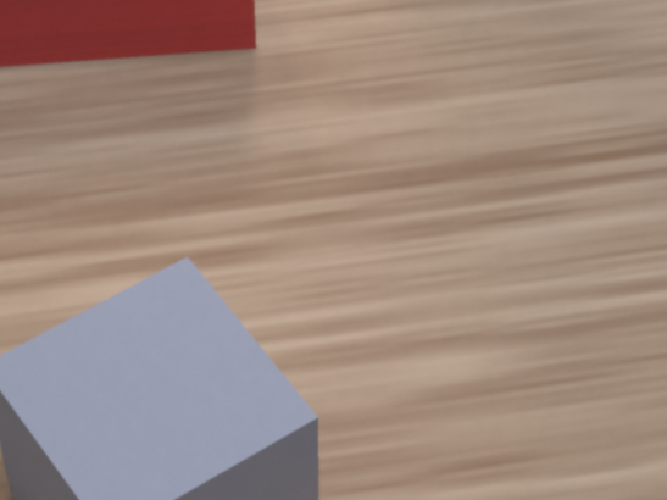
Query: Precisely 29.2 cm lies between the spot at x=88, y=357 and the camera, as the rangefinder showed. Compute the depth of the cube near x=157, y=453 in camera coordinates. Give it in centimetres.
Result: The depth is 28.3 cm.
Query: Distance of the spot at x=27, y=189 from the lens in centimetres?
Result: The depth is 34.9 cm.
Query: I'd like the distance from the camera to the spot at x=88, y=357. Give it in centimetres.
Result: 29.2 cm from the camera.
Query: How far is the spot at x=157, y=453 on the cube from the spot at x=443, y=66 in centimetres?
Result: Straight line: 10.6 cm.
